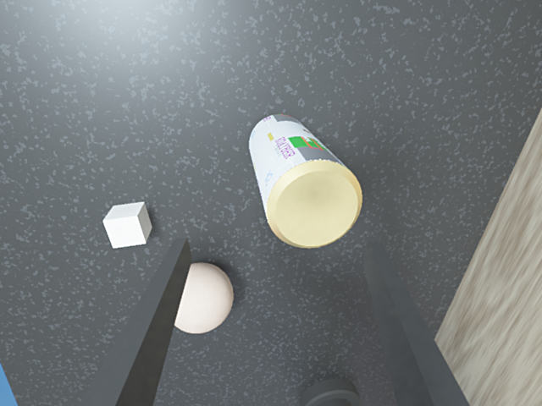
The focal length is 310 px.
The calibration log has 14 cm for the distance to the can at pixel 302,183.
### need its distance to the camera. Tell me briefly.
The answer is 14 cm.

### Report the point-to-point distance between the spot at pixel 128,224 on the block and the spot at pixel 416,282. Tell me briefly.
Straight line: 30.2 cm.

